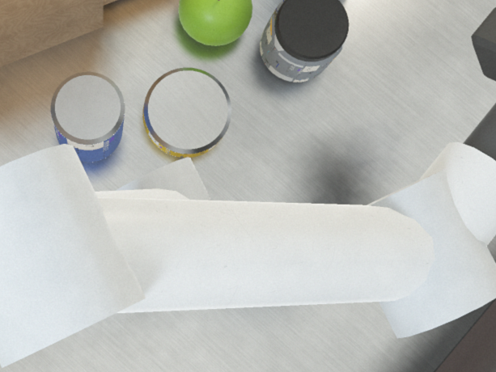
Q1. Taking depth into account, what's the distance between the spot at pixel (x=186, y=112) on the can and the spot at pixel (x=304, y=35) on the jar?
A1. Around 13.5 centimetres.

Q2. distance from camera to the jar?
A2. It's 102.4 centimetres away.

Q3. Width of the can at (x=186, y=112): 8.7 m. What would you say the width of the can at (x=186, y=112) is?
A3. That 8.7 m doesn't fit this picture. I'd estimate 8.7 centimetres.

